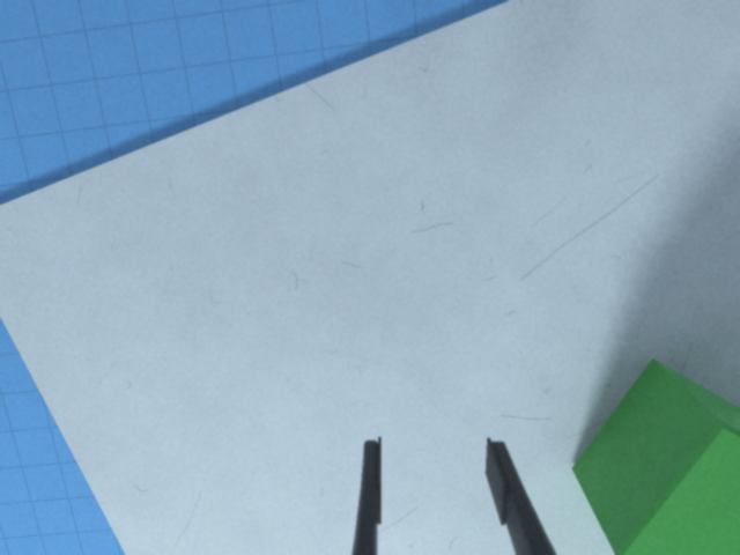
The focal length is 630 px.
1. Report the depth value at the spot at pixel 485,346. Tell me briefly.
The depth of the spot at pixel 485,346 is 187 mm.
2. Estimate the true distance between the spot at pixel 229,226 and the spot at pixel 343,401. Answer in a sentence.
A straight line from the spot at pixel 229,226 to the spot at pixel 343,401 would be 63 mm long.
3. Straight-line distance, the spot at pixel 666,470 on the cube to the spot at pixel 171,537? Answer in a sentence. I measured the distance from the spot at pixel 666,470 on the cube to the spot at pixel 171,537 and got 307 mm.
The distance from the spot at pixel 666,470 on the cube to the spot at pixel 171,537 is 307 mm.
